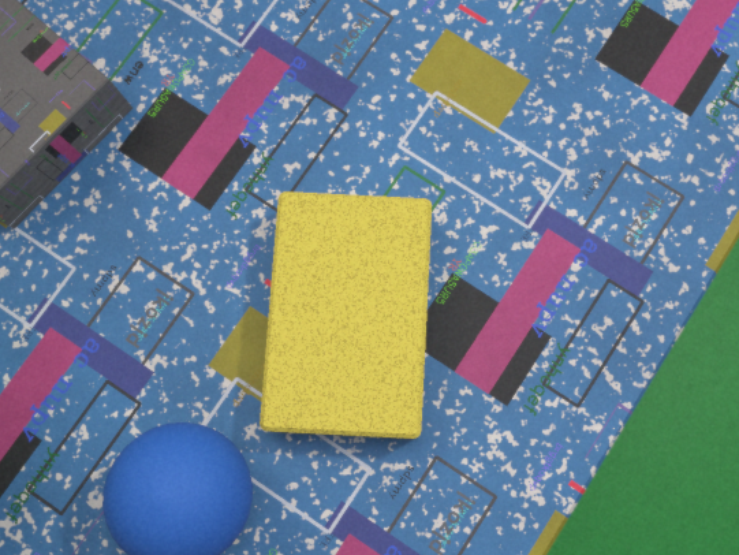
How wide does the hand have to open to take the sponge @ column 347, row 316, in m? 0.072
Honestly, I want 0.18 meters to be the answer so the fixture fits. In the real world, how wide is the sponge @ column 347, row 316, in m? 0.072
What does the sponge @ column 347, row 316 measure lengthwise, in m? 0.112
